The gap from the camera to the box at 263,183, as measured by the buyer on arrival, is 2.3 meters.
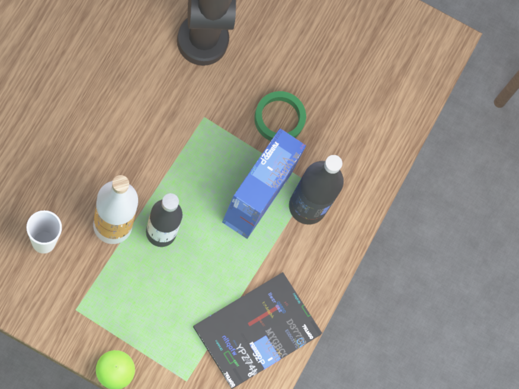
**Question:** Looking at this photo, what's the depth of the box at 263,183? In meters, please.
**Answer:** 2.3 meters

